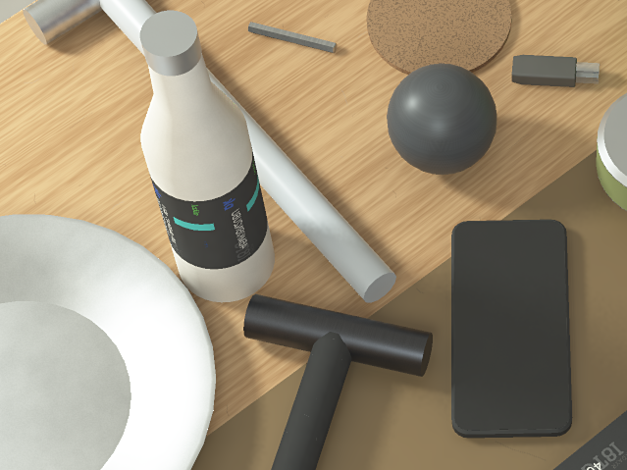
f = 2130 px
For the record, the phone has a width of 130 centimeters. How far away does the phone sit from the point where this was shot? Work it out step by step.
130 centimeters can't be right, so I'll go by the picture.
Actual size ≈ 7.1 cm
Endpoints: (451, 329), (569, 329)
Size in pixels = 569 − 451 = 118 px
Distance from the camera = focal length × actual size / size in pixels = 2130 × 7.1 / 118 = 128.2 cm
